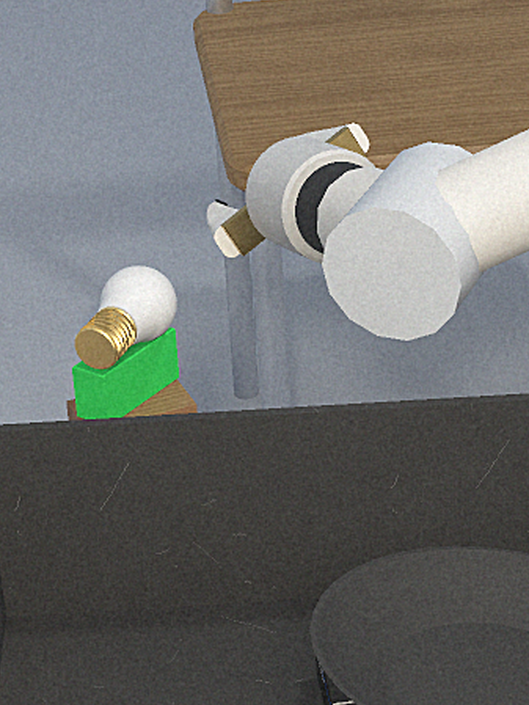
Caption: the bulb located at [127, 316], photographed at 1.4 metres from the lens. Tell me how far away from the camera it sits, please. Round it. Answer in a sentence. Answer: You said it's 1.4 metres.
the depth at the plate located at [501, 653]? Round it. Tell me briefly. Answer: Depth: 1.3 metres.
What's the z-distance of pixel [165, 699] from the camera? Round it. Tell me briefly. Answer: 1.3 metres.
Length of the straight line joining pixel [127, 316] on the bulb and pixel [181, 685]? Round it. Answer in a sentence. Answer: It comes to 0.2 metres.
